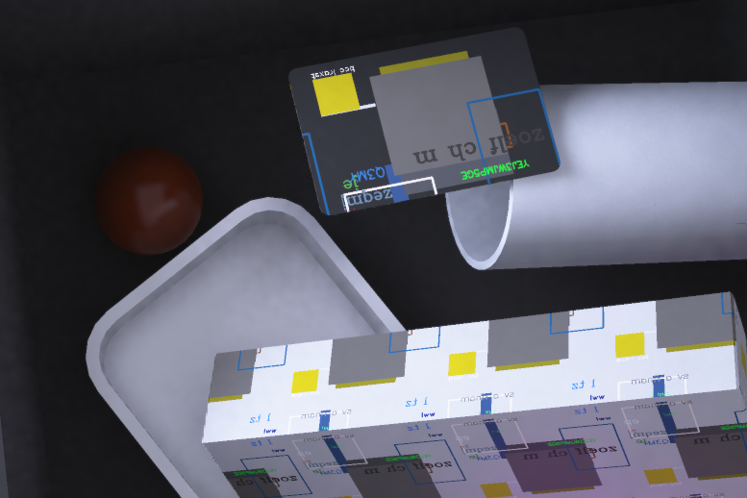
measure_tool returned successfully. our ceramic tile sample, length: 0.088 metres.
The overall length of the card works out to 0.086 metres.
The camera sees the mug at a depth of 0.654 metres.
